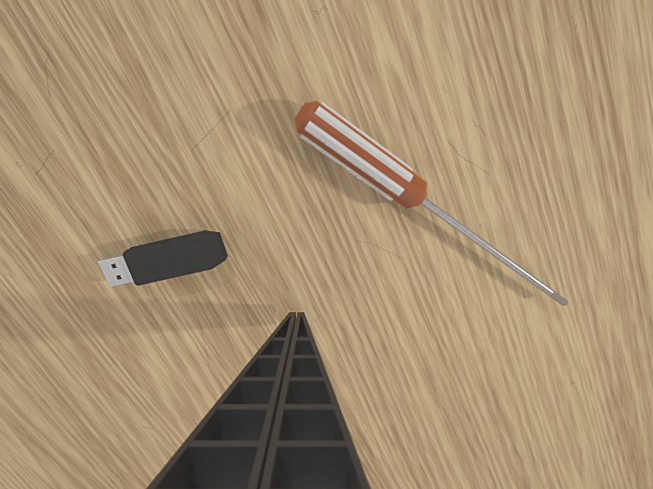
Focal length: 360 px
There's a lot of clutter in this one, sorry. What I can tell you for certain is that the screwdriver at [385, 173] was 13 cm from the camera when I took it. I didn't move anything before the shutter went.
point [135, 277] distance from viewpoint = 15 cm
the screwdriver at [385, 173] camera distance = 13 cm
